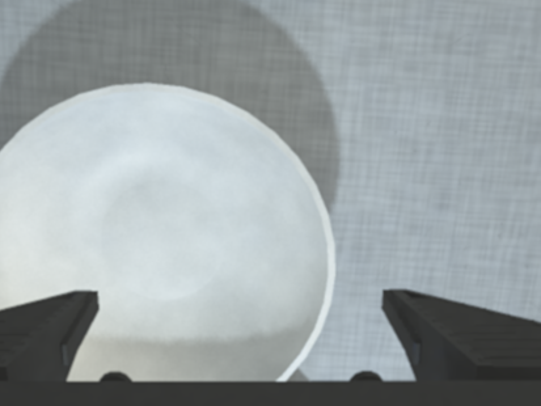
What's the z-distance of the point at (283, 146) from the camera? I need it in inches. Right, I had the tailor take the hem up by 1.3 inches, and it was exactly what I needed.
8.9
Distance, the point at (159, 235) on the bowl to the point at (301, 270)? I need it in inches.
2.9
